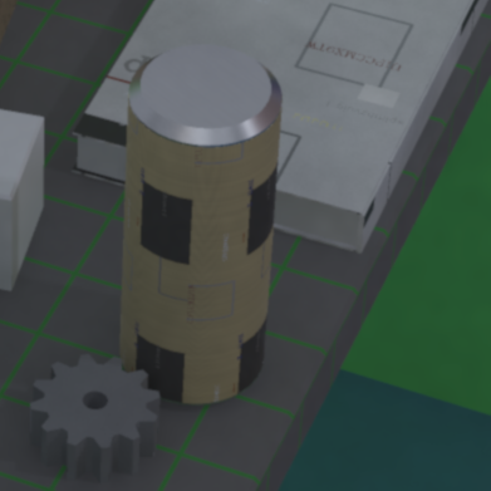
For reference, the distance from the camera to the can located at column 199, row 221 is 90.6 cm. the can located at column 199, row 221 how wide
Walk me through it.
Distance from the camera ≈ 90.6 cm, as given
Edges: (125, 221), (273, 228)
Span in the image = sqrt((273 - 125)^2 + (228 - 221)^2) = 148 px
Focal length ≈ 3330 px
True span = distance from the camera * span in the image / focal length = 90.6 * 148 / 3330 = 4.0 cm
